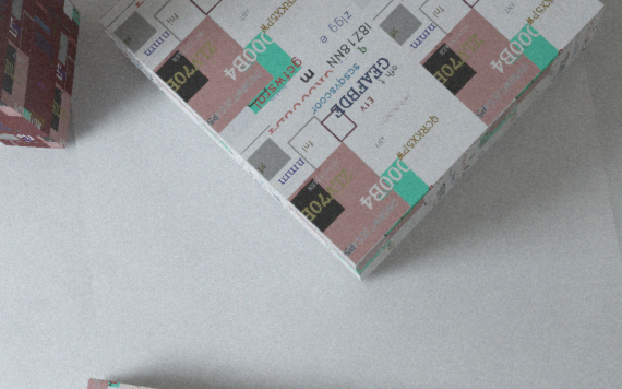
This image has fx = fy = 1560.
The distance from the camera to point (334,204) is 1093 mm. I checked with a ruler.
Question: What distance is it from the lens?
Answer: 1093 mm

